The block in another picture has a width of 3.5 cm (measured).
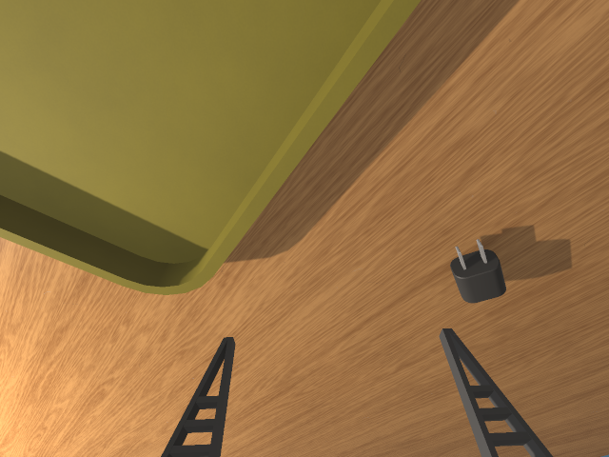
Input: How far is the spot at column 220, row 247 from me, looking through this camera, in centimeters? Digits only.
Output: 19.1
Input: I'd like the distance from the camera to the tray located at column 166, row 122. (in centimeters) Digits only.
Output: 16.8
